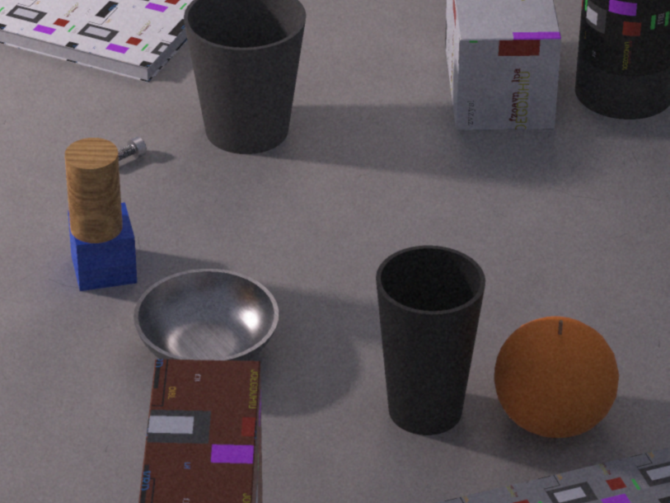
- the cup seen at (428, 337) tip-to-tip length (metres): 0.12
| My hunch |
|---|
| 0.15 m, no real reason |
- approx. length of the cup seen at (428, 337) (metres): 0.12
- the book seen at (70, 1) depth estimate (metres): 1.89
